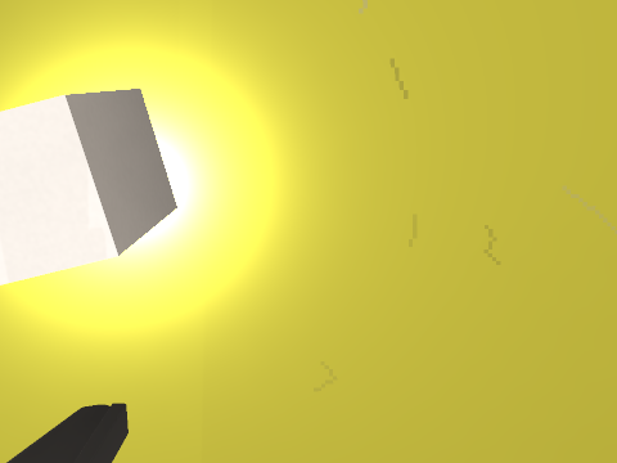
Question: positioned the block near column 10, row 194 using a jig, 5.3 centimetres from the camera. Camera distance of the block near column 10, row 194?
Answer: 5.3 centimetres

